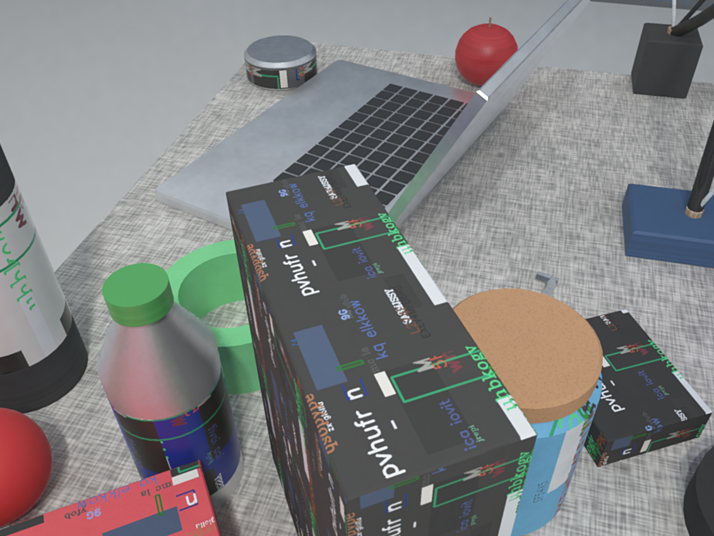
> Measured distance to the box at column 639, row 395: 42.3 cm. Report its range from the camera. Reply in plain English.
It's 42.3 cm.
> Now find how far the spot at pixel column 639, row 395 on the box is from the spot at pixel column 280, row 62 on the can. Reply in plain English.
It comes to 53.8 cm.
